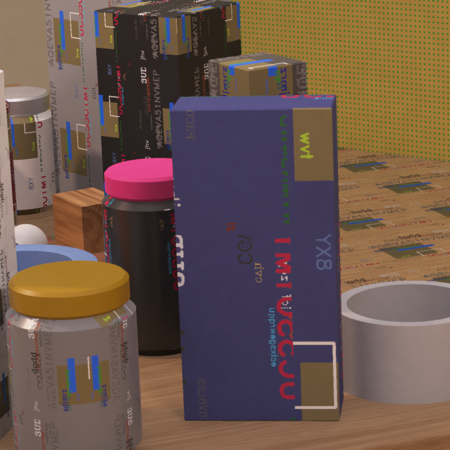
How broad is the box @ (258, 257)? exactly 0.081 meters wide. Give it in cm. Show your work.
Real size ≈ 8.1 cm (your figure)
No estimate is needed, so the answer is 8.1 cm.
